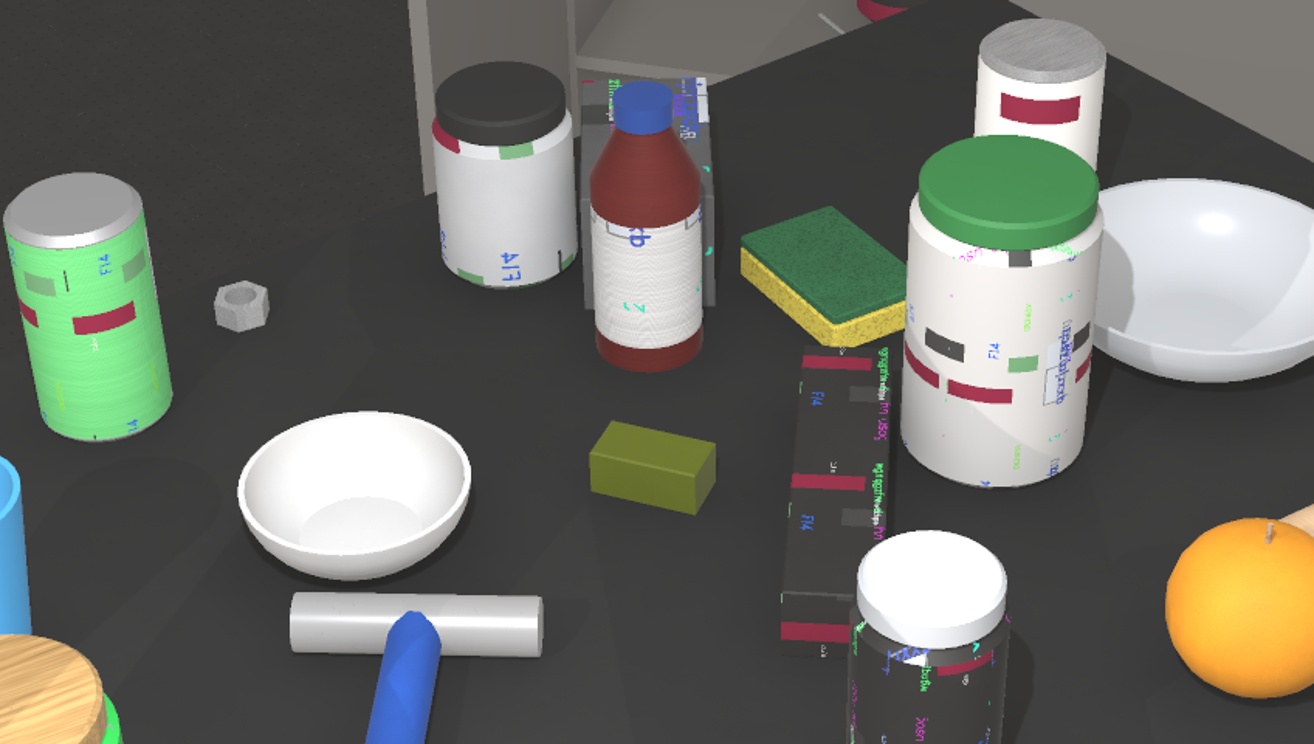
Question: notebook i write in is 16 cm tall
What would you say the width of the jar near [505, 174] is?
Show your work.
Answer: Depth ≈ 136.6 cm
Edges: (436, 178), (574, 172)
Span in pixels = √((574 − 436)² + (178 − 172)²) = 138 px
Focal length ≈ 2580 px
True span = depth × span in pixels ÷ focal length = 136.6 × 138 ÷ 2580 = 7.3 cm
